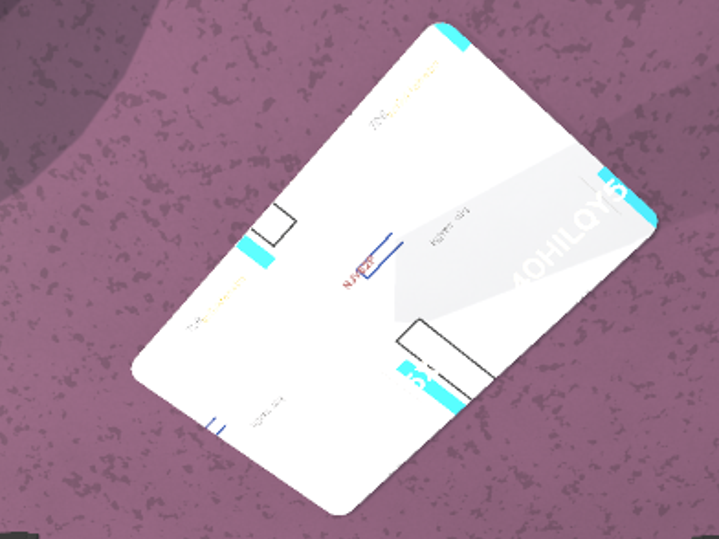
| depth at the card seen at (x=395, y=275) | 14.9 cm. |
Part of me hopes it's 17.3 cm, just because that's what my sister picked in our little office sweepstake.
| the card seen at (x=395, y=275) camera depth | 14.9 cm. |
